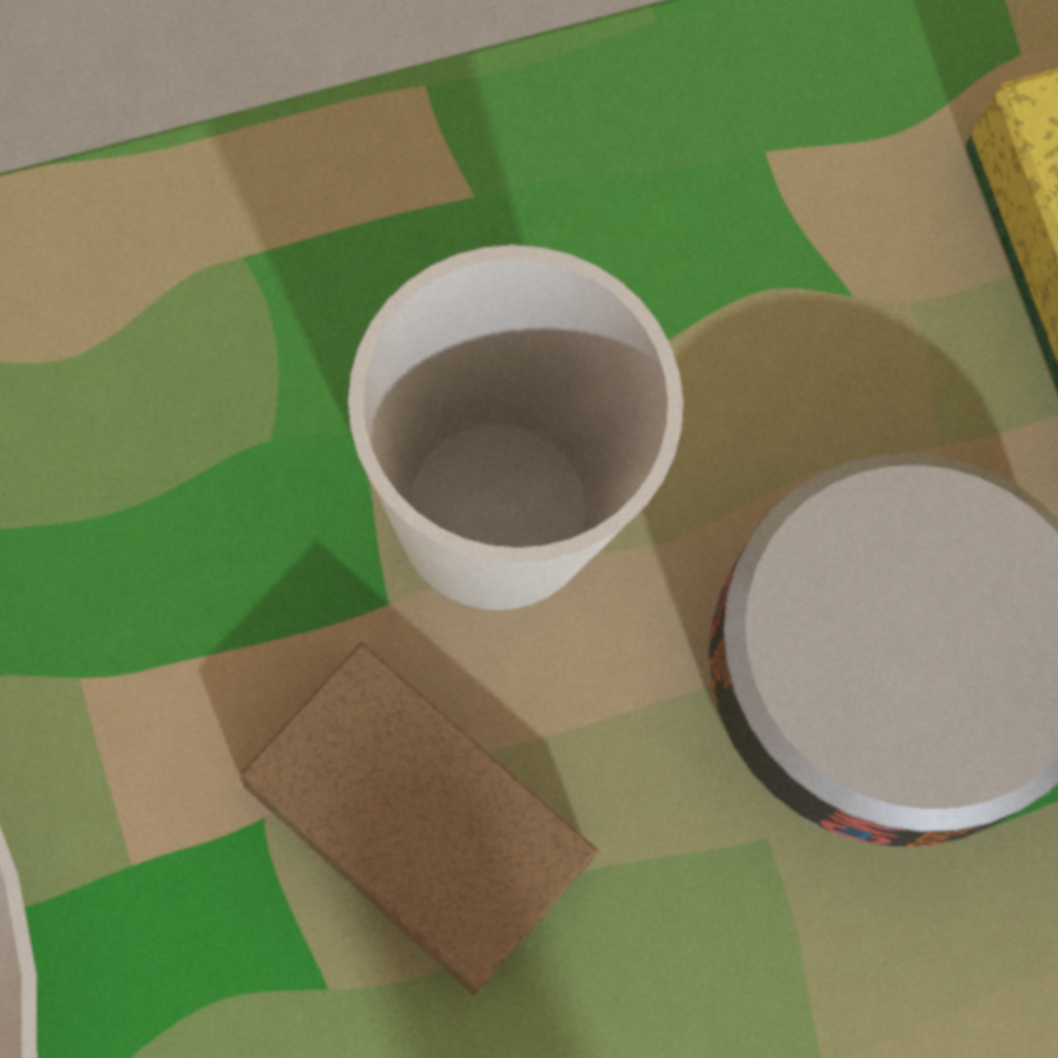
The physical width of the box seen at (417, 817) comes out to 1.6 inches.
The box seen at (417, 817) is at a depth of 20.8 inches.
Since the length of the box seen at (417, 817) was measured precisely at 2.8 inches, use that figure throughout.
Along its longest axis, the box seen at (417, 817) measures 2.8 inches.
